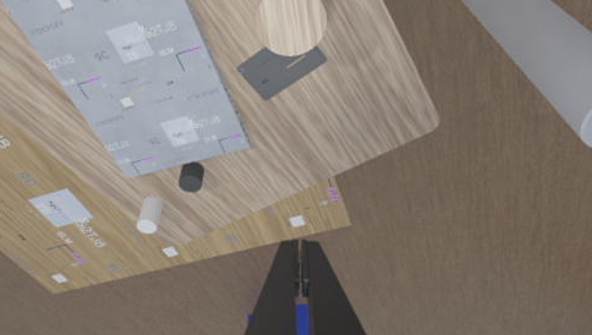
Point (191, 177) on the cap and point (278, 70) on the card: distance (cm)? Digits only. 17.5
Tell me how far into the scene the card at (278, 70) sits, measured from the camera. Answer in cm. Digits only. 48.7
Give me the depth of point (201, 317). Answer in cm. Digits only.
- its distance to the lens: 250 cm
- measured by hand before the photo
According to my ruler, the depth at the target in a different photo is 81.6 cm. 250
